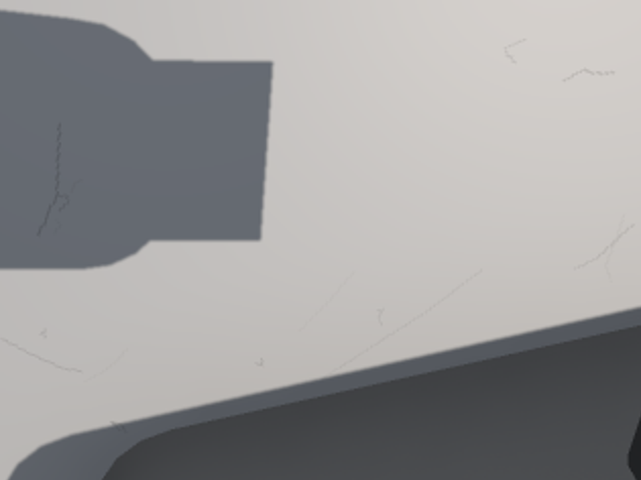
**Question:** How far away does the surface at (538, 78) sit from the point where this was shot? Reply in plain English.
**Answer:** It's about 17.4 cm away.

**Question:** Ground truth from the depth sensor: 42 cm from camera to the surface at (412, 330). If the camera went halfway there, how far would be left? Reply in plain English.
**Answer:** It works out to 21 cm.

